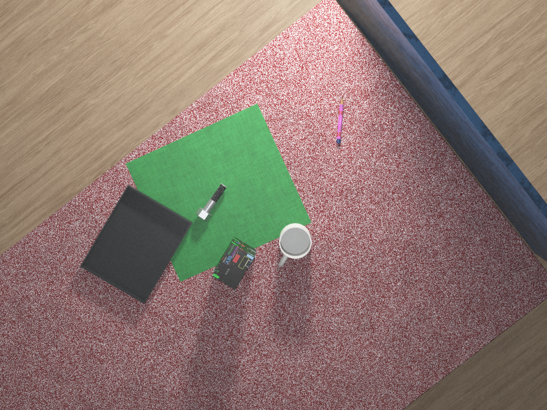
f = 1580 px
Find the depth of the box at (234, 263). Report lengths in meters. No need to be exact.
roughly 3.8 m
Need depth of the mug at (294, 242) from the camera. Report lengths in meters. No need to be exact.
roughly 4 m
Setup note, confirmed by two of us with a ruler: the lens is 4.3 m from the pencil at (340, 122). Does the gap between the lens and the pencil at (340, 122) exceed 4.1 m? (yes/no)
yes
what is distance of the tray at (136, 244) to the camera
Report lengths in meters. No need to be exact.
roughly 4.3 m
